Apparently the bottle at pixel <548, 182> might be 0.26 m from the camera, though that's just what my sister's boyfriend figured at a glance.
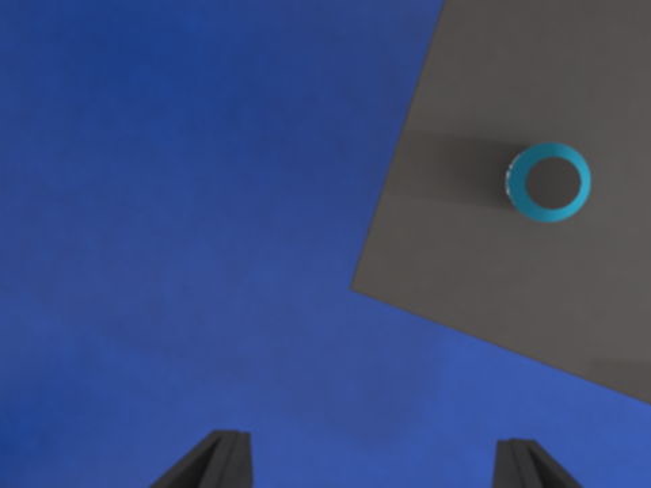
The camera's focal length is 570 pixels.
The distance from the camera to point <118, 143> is 1.267 m.
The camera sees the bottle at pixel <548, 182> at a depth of 0.313 m.
